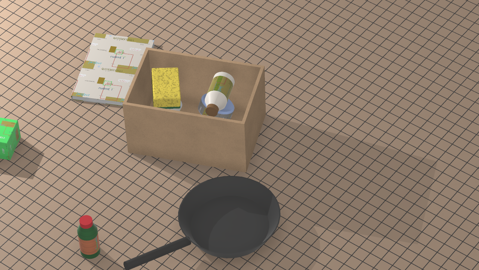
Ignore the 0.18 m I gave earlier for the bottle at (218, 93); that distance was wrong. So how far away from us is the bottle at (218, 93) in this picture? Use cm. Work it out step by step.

Actual size ≈ 5.2 cm
Edge pixels: (208, 90), (228, 98)
Size in the image = √((228 − 208)² + (98 − 90)²) = 22 px
Focal length ≈ 1680 px
Distance = focal length × actual size / size in the image = 1680 × 5.2 / 22 = 397.1 cm
